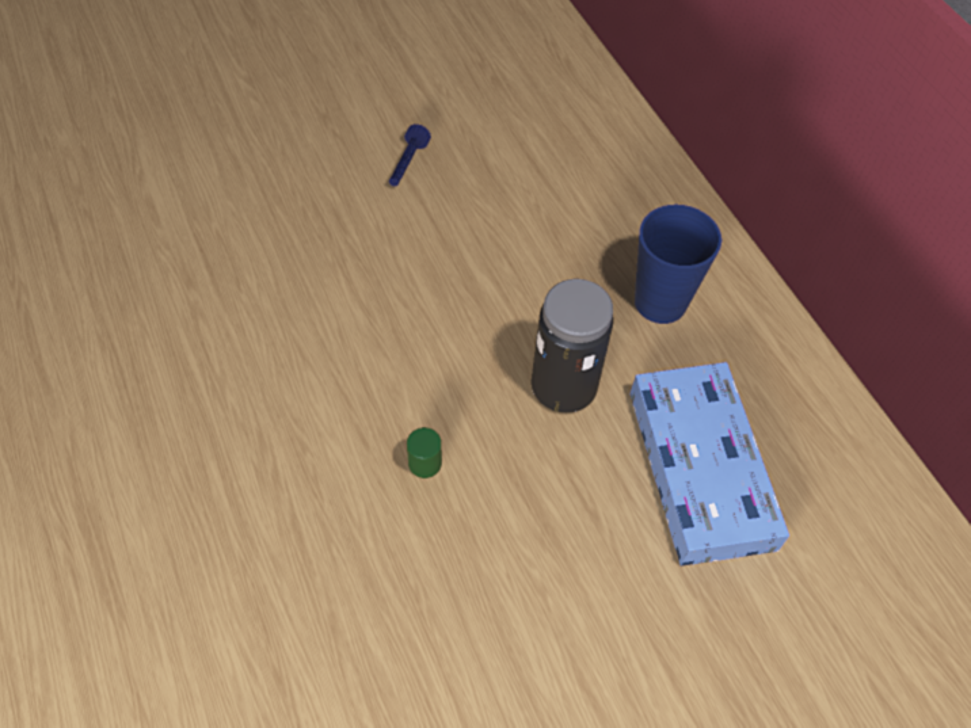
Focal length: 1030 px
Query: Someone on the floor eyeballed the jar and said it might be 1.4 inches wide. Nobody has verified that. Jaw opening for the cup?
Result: ~2.6 inches
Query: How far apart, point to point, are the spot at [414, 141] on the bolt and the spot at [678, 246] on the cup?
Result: ~12.7 inches
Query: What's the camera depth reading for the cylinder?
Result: ~35.9 inches
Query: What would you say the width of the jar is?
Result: ~2.4 inches
